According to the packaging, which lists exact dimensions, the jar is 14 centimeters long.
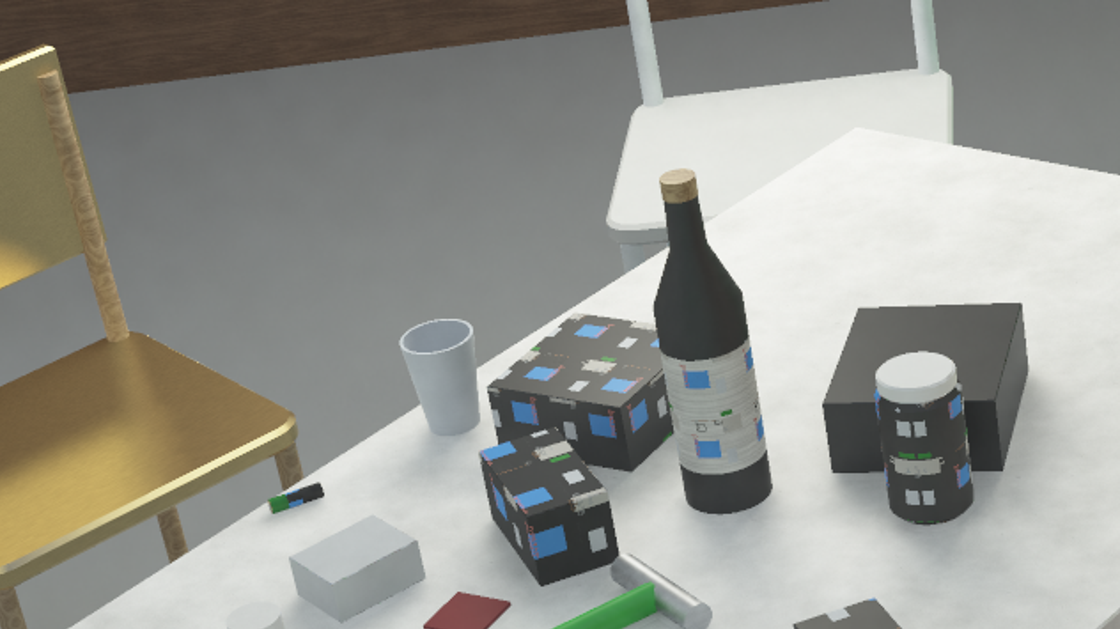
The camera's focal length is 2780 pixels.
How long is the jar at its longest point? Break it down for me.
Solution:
Actual size ~ 14.0 cm, as given
Answer: 14.0 cm
